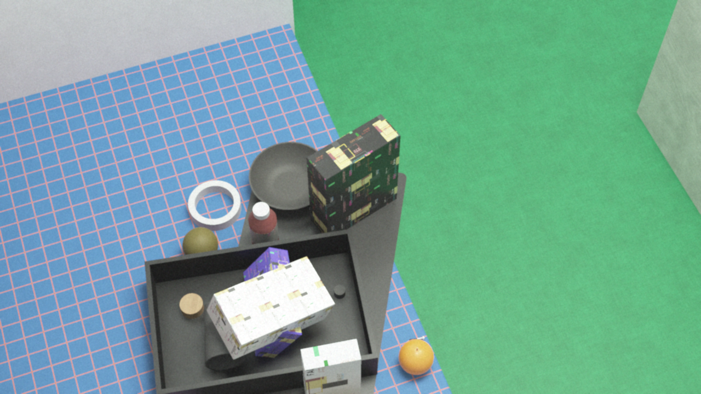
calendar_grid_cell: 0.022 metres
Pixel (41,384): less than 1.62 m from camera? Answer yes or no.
no
